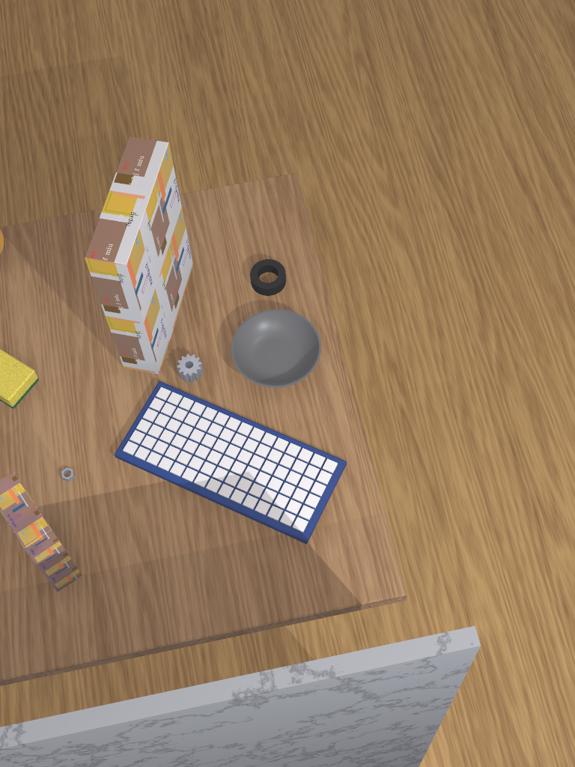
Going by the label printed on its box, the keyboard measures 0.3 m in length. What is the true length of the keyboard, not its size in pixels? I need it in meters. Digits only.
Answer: 0.3
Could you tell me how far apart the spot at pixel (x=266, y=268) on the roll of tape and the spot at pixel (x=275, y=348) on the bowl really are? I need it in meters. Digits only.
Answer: 0.14
